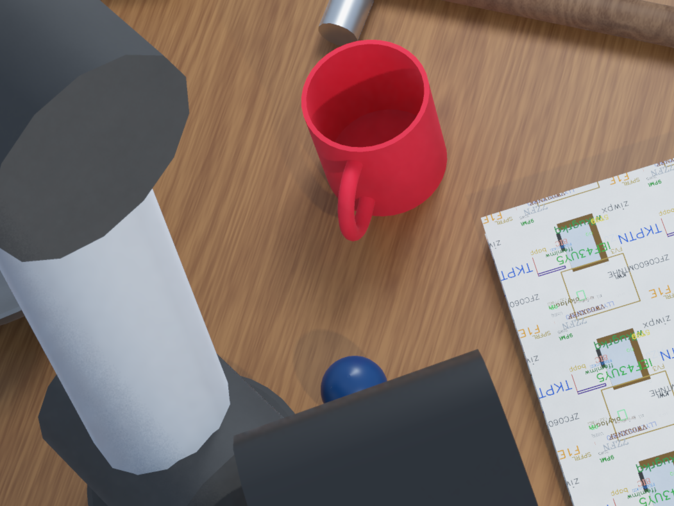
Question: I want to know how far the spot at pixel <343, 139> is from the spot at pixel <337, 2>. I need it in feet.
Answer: 0.3 feet

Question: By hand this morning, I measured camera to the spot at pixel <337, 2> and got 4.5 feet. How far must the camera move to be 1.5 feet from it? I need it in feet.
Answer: 3 feet

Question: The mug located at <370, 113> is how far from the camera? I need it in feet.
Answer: 4.4 feet

